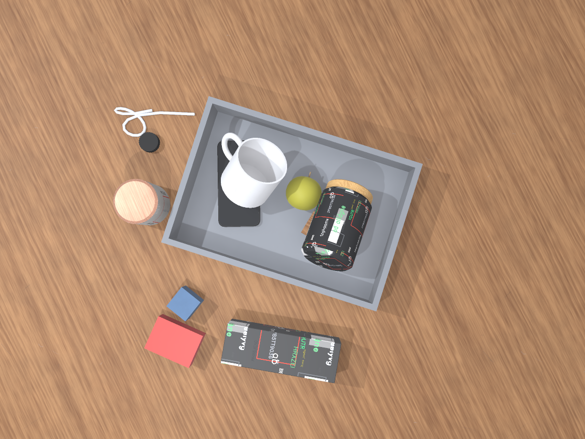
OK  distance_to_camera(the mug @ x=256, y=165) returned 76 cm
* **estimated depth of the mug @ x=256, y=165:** 76 cm
